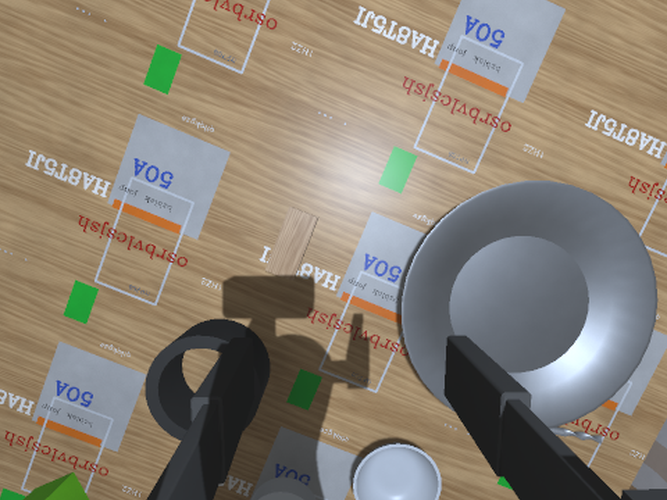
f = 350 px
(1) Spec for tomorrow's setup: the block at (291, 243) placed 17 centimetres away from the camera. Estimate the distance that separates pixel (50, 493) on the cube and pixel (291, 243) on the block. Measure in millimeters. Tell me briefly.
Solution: From pixel (50, 493) on the cube to pixel (291, 243) on the block it is 327 mm.
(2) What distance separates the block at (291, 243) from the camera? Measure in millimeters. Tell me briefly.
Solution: The block at (291, 243) has a depth from the camera of 312 mm.
